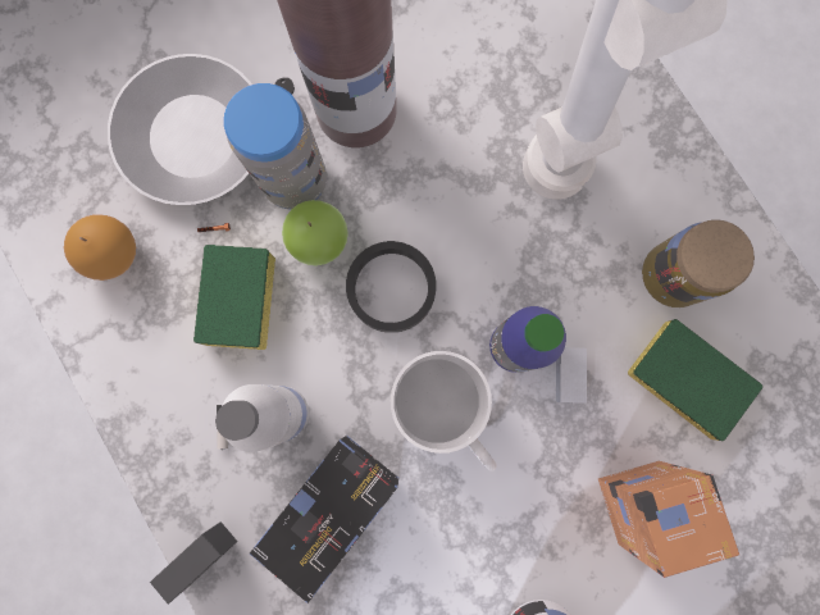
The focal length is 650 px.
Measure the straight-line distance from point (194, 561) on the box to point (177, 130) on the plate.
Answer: 441 millimetres.
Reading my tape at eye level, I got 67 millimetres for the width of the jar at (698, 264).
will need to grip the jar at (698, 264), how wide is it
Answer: 67 millimetres.
